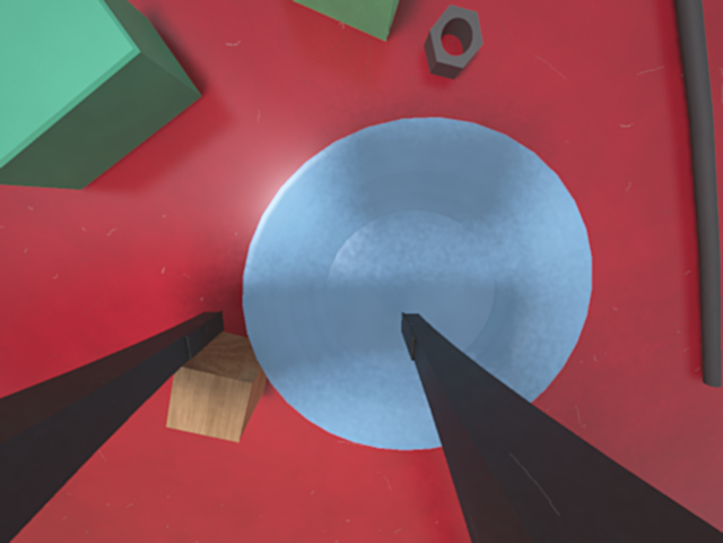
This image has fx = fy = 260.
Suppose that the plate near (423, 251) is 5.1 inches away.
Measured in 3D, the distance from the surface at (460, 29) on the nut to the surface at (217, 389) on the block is 7.3 inches.
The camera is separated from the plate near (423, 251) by 5.1 inches.
